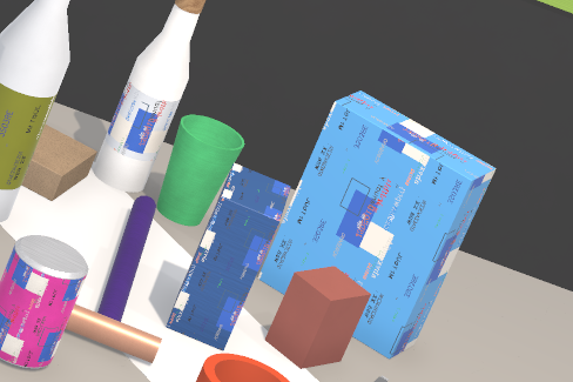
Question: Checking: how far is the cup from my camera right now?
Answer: 3.44 m.

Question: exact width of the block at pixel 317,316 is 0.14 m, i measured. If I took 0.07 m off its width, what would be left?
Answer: 0.07 m.

